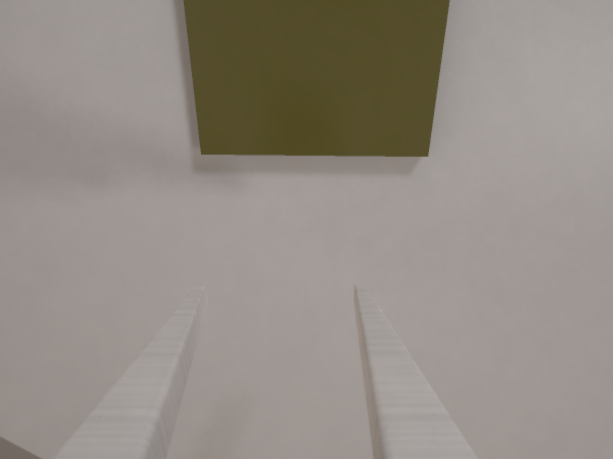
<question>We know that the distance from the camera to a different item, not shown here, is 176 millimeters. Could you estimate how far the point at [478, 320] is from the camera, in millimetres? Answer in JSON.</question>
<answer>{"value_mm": 233}</answer>
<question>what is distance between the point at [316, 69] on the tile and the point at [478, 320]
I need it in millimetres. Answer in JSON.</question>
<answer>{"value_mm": 147}</answer>
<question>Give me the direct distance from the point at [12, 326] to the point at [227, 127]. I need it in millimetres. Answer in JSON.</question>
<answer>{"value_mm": 164}</answer>
